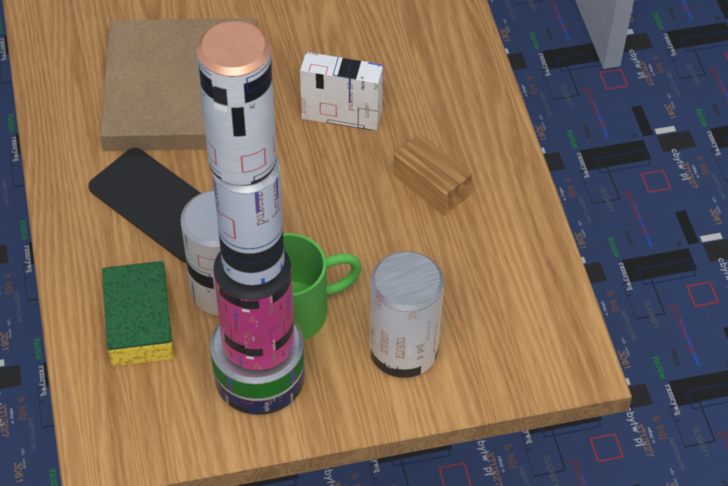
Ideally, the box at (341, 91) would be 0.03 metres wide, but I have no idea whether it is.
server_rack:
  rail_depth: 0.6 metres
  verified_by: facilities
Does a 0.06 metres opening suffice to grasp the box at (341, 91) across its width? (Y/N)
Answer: N
